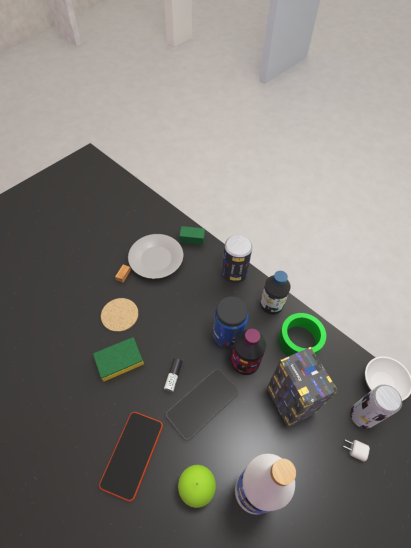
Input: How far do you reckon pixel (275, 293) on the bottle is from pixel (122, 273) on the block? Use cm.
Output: 38.8 cm.
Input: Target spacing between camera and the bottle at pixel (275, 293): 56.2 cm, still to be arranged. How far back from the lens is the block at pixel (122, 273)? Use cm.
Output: 99.2 cm.
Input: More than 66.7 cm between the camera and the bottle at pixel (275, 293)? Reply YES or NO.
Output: YES.
